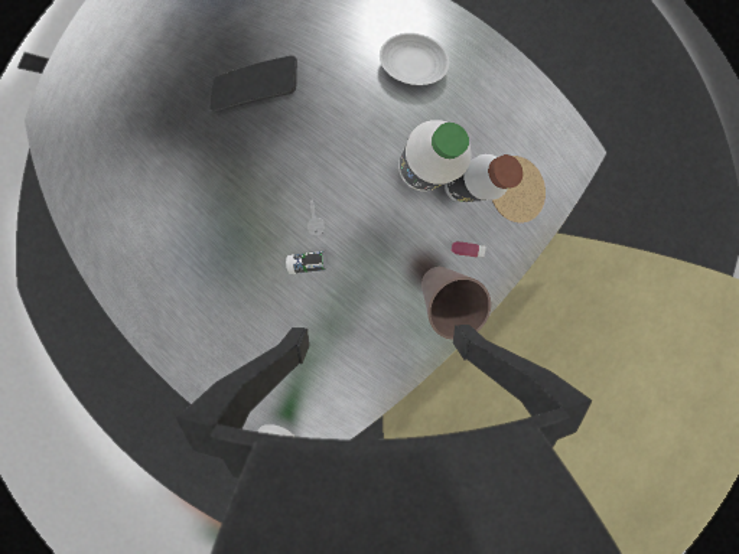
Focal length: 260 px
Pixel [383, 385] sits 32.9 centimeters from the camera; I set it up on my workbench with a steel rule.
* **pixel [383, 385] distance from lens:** 32.9 centimeters
